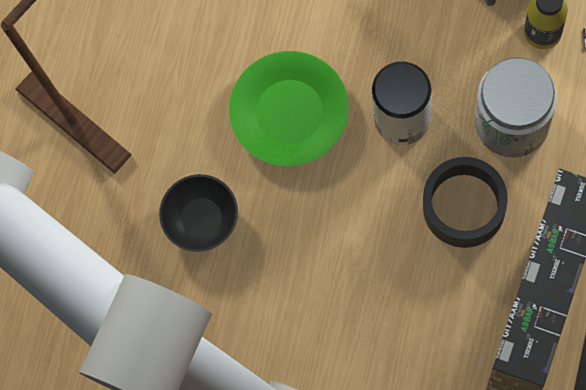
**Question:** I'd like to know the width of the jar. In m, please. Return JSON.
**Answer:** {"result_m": 0.09}

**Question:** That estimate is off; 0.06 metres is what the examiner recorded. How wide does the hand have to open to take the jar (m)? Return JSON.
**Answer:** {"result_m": 0.06}

